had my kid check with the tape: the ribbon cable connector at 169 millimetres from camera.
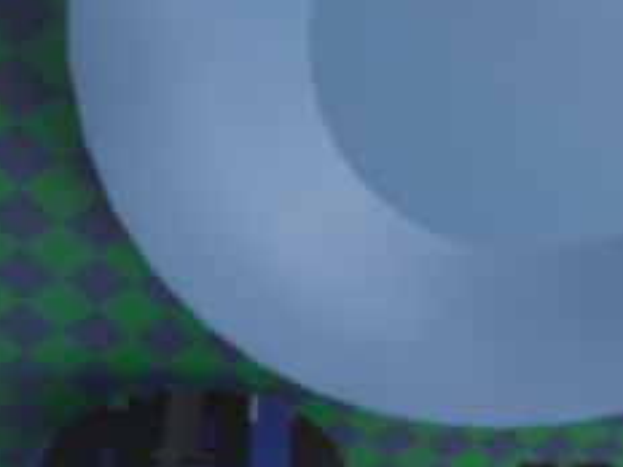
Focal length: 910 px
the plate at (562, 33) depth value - 177 millimetres
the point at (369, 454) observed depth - 258 millimetres
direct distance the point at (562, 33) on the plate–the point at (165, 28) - 76 millimetres
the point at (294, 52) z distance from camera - 178 millimetres
